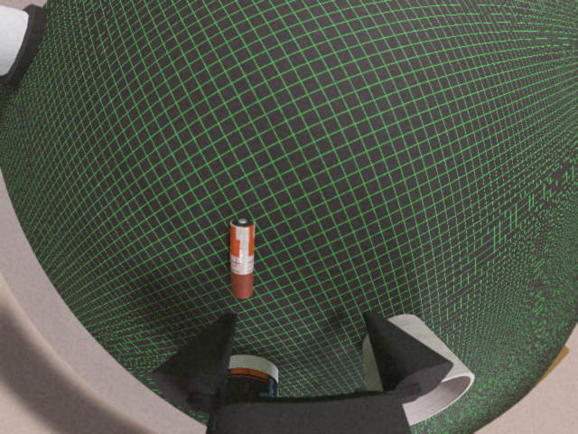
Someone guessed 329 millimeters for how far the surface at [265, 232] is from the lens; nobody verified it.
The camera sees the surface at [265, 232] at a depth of 139 millimeters.
